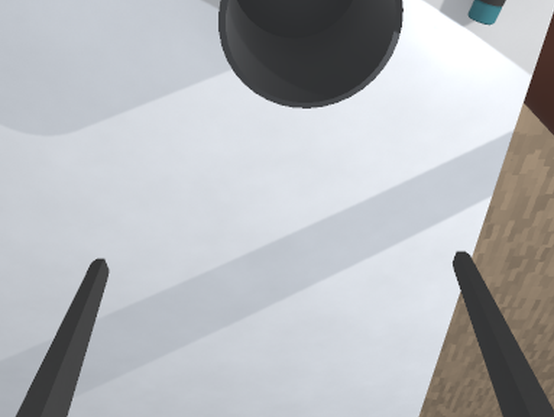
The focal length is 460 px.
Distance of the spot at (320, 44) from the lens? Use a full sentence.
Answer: The spot at (320, 44) has a depth from the camera of 26 centimeters.
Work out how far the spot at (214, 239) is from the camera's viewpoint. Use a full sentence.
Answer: The depth of the spot at (214, 239) is 39.2 centimeters.
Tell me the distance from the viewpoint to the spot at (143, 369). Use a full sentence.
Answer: The spot at (143, 369) has a depth from the camera of 52.5 centimeters.
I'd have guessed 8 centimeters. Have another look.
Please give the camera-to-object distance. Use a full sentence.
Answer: The camera sees the spot at (143, 369) at a depth of 52.5 centimeters.
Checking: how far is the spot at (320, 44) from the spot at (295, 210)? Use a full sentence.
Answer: The distance from the spot at (320, 44) to the spot at (295, 210) is 14.9 centimeters.
